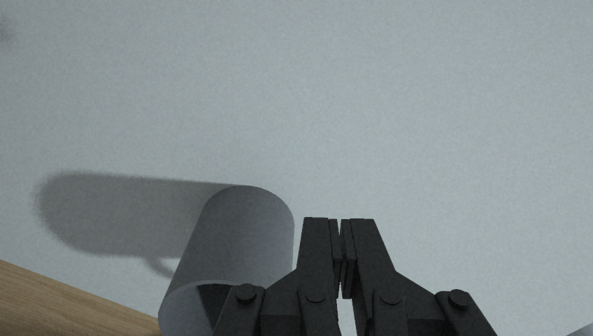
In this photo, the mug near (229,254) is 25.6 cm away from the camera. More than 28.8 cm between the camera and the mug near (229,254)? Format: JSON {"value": false}
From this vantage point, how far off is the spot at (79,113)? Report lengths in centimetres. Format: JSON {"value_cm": 30.7}
